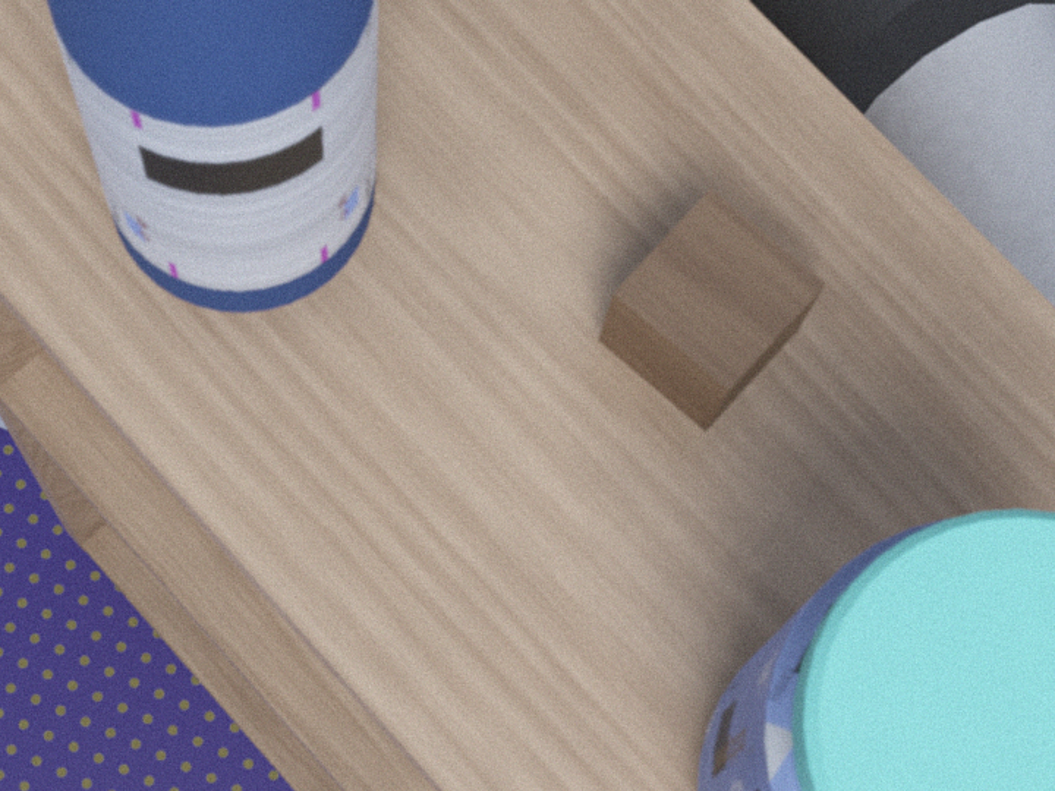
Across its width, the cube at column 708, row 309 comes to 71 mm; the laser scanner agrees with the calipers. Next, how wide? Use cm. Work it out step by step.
True span = 7.1 cm (given)
So the width is 7.1 cm.
